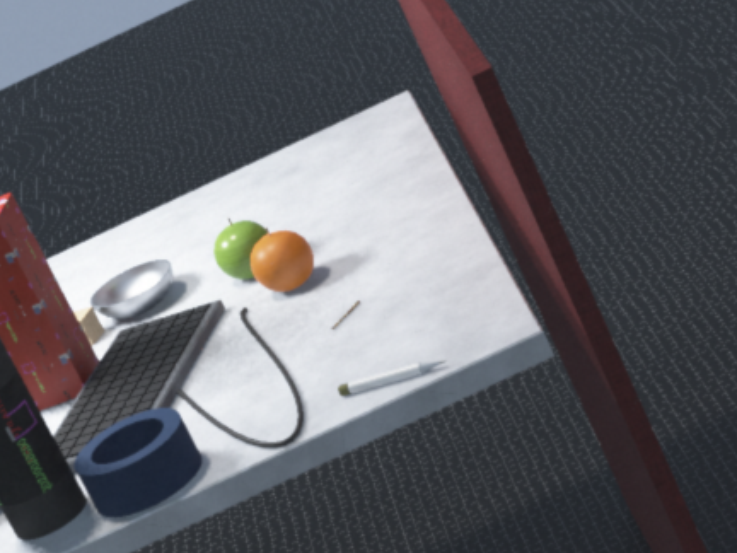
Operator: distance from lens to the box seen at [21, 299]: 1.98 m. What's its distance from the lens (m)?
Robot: 1.98
